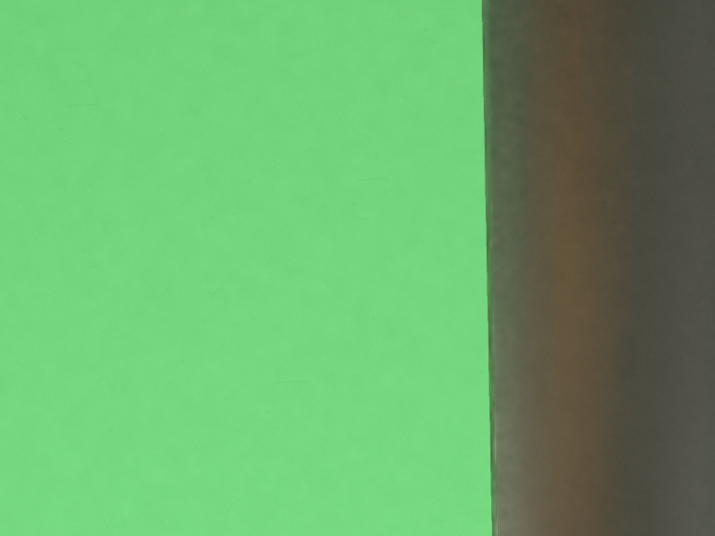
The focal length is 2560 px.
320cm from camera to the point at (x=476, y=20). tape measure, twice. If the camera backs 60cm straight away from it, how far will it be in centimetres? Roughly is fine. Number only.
380
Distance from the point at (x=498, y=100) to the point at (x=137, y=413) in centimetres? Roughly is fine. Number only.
192
